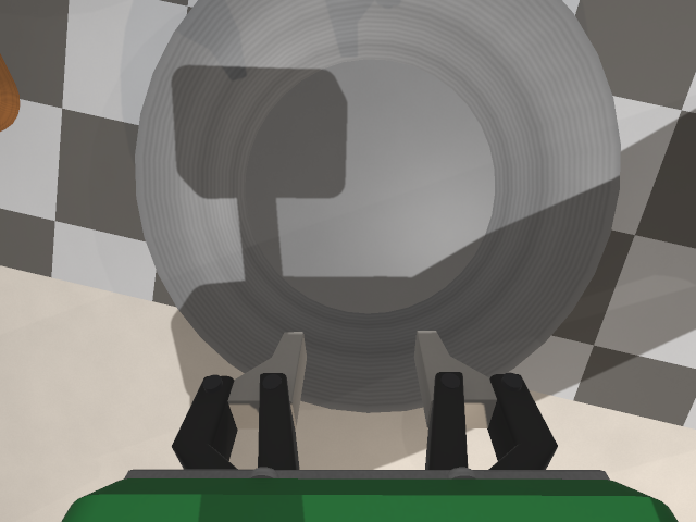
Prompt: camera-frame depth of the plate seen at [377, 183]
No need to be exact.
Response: Depth: 15 centimetres.

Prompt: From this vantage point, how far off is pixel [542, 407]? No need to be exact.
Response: 17 centimetres.

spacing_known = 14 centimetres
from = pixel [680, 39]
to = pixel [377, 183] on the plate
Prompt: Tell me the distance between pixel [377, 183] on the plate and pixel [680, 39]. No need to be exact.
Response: It's 14 centimetres.

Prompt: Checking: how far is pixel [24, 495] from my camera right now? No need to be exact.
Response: 22 centimetres from the camera.

